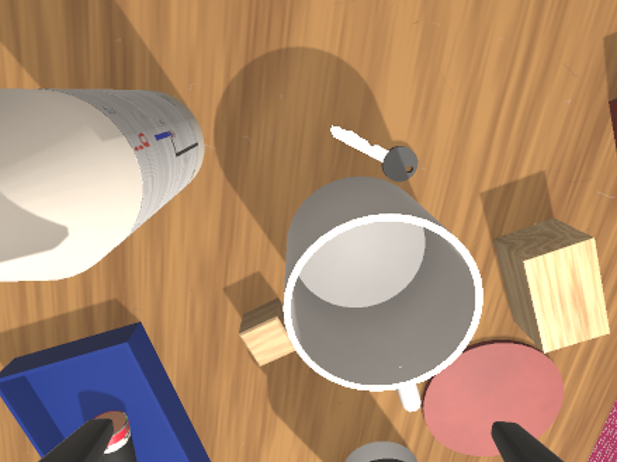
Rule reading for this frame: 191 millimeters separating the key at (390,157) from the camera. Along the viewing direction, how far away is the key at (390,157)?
The stated value is 191 millimeters.
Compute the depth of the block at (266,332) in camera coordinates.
That's 197 millimeters.
